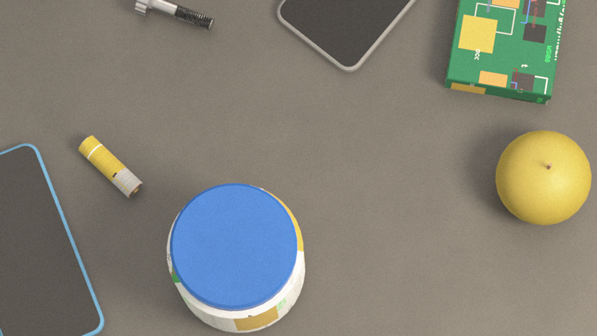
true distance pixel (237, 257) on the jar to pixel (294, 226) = 4.2 cm
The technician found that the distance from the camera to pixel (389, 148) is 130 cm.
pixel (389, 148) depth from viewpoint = 130 cm
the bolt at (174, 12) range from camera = 130.9 cm
